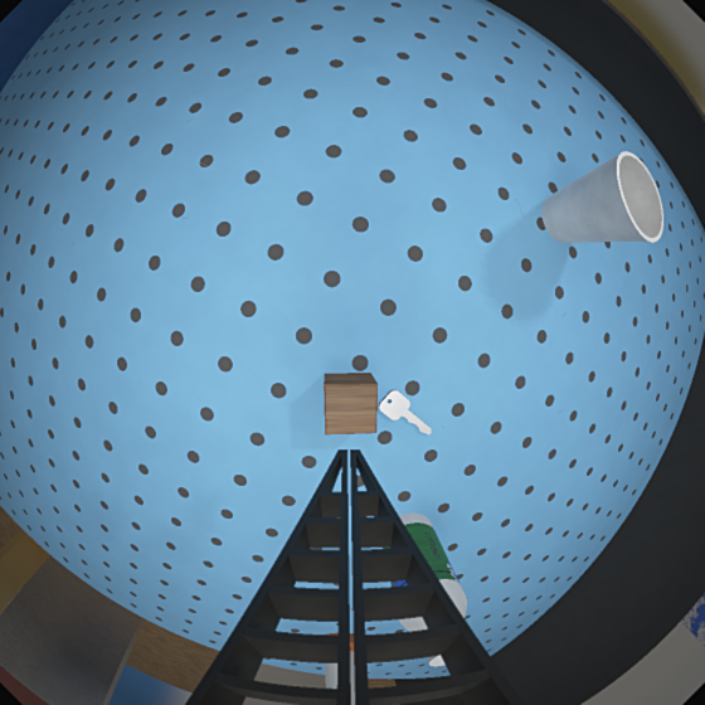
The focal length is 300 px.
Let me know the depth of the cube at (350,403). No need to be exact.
20 cm.
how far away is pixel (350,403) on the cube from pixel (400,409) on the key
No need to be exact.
6 cm.
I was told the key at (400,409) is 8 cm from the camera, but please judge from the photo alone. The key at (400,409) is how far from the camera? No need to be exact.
24 cm.
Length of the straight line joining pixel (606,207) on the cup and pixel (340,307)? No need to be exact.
22 cm.
